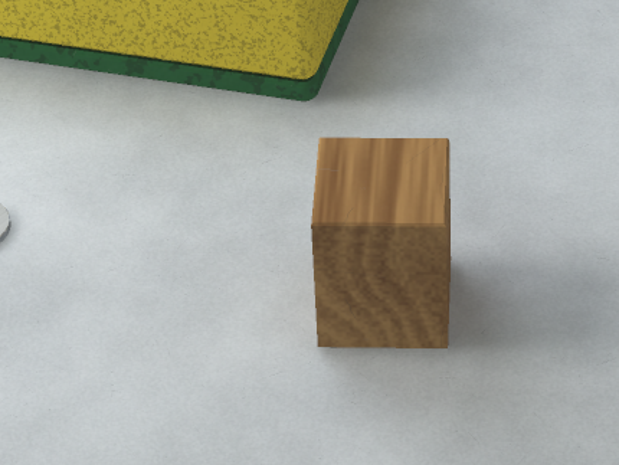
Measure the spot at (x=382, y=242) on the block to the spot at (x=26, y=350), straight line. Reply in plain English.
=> Between the spot at (x=382, y=242) on the block and the spot at (x=26, y=350), the distance is 9 centimetres.
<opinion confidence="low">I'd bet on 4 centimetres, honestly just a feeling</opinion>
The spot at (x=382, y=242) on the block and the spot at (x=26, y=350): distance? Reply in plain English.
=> In the real scene, the spot at (x=382, y=242) on the block and the spot at (x=26, y=350) are separated by 9 centimetres, point to point.
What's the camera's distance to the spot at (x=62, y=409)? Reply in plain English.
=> The spot at (x=62, y=409) sits 63 centimetres from the camera.
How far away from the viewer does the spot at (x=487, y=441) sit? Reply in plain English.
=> Along the camera's viewing axis, the spot at (x=487, y=441) is 62 centimetres out.
